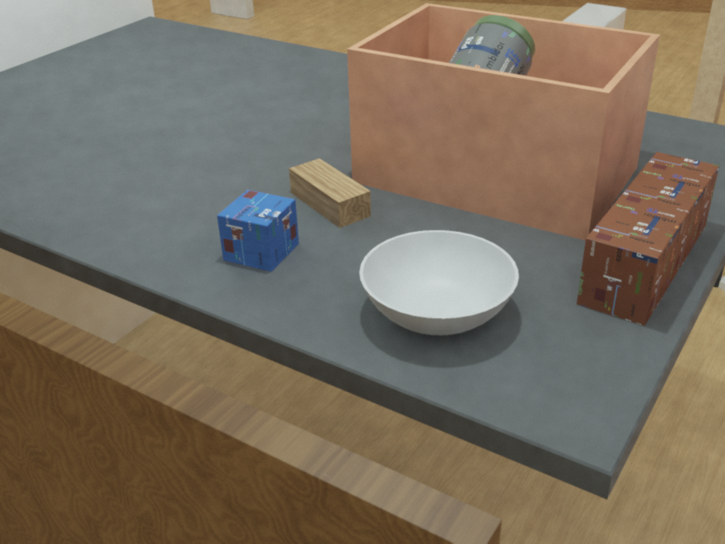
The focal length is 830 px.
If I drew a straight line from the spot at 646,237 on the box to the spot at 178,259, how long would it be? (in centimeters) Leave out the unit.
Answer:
48
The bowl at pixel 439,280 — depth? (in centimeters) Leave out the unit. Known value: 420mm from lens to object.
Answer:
42
